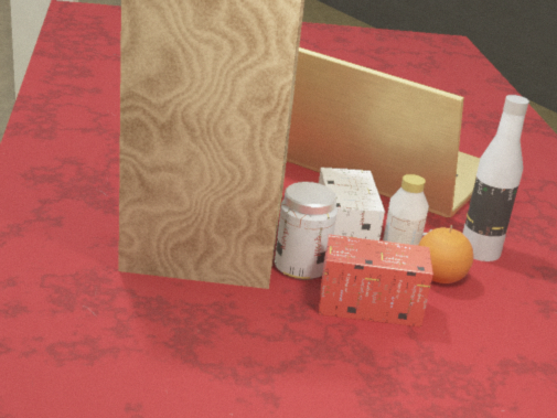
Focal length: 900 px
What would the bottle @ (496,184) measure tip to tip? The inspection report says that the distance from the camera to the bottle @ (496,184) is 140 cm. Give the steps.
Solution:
Depth ≈ 140.0 cm (given)
Edges: (477, 259), (518, 96)
Apparent span = √((518 − 477)² + (259 − 96)²) = 168 px
True span = depth × apparent span / focal length = 140.0 × 168 / 900 = 26.1 cm
